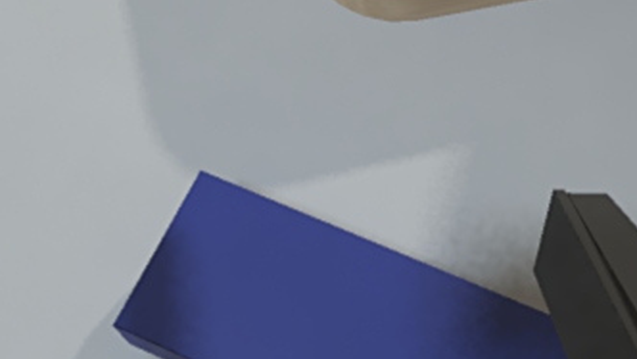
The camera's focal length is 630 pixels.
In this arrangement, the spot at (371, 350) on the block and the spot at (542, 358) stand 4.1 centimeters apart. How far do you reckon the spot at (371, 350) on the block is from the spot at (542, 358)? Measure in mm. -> According to the information above, 41 mm.
